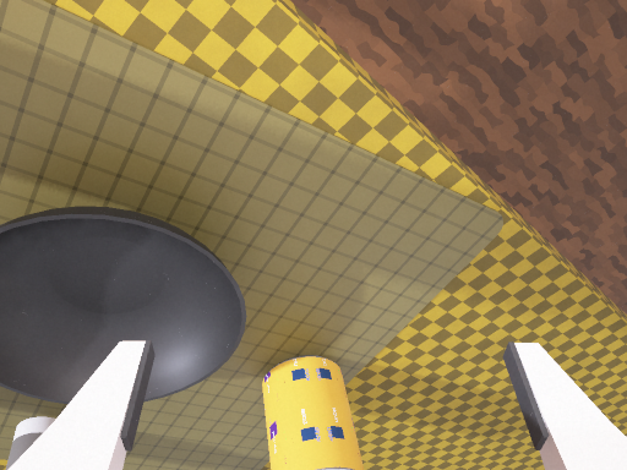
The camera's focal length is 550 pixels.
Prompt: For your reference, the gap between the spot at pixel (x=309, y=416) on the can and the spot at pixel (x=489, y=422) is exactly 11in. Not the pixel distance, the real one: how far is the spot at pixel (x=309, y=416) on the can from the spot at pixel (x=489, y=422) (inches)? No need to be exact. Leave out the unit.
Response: 11

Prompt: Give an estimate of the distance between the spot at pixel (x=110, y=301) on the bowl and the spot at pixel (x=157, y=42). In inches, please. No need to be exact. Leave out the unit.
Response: 7

